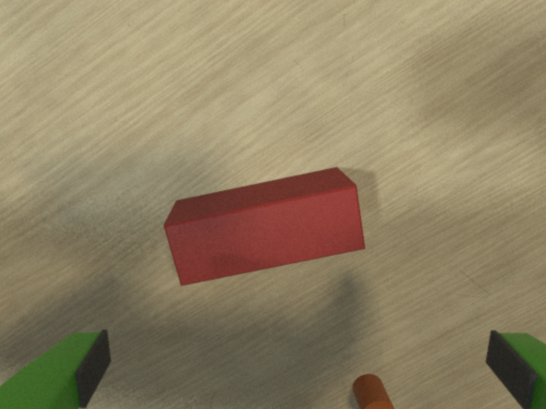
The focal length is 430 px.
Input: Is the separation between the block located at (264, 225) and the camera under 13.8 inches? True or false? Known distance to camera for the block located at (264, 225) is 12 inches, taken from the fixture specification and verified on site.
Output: true
